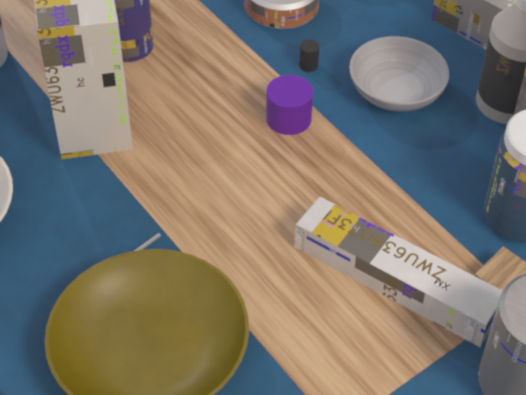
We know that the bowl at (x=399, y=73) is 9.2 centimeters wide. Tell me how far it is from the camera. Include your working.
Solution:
Actual span ≈ 9.2 cm (as stated)
Edge pixels: (351, 74), (448, 74)
Span in pixels = 448 - 351 = 97 px
Focal length ≈ 1070 px
Depth = focal length · actual span / span in pixels = 1070 · 9.2 / 97 = 101.5 cm
